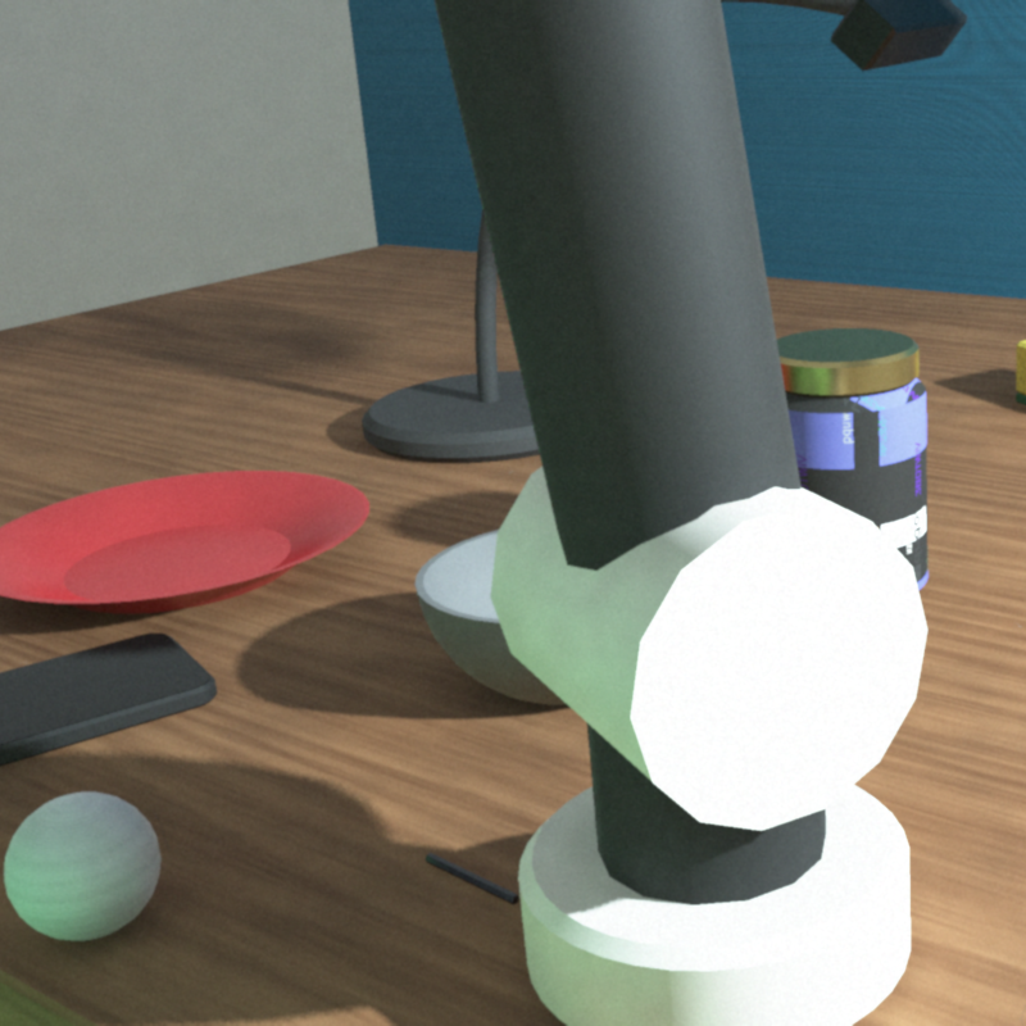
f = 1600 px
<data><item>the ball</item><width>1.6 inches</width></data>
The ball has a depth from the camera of 17.4 inches.
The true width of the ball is 1.6 inches.
